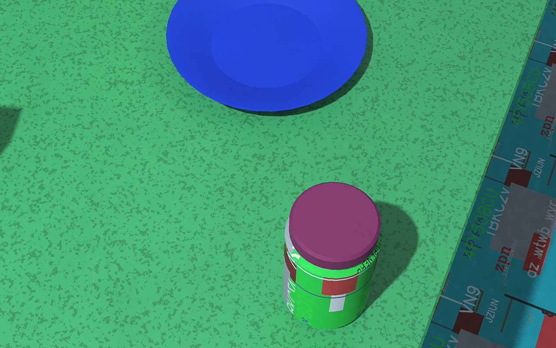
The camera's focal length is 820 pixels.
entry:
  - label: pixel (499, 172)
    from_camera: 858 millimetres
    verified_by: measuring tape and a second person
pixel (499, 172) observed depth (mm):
858
